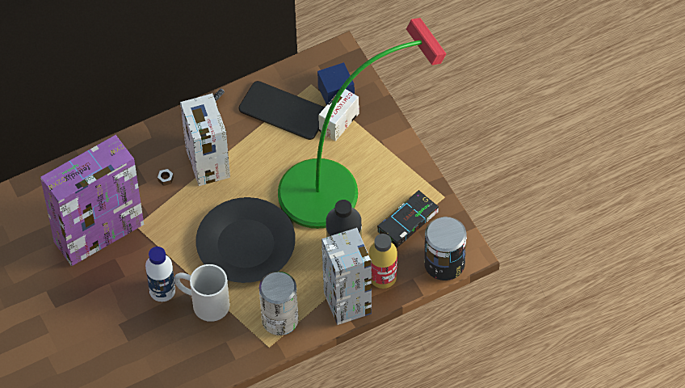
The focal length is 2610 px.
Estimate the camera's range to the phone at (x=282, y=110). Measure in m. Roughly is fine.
4.9

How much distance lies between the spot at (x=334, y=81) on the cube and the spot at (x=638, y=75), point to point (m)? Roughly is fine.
1.3

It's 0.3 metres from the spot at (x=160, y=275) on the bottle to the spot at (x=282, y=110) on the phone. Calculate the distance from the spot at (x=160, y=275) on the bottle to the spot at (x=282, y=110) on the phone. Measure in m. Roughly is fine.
0.3

